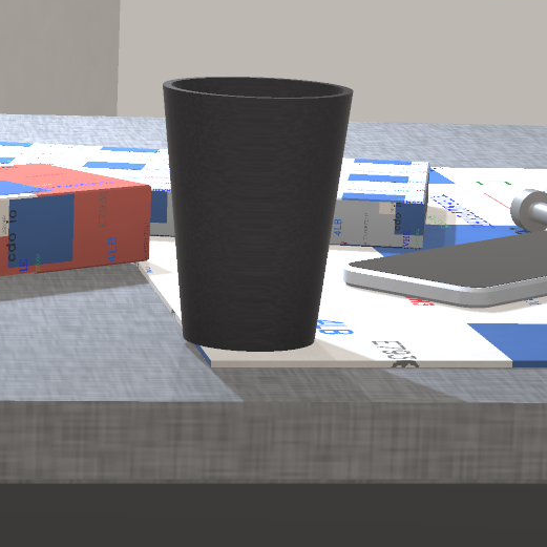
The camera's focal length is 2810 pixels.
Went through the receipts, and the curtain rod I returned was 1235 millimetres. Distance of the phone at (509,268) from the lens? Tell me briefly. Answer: Roughly 1133 millimetres from the viewpoint.
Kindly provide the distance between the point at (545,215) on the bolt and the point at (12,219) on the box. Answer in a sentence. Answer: My estimate is 270 millimetres.
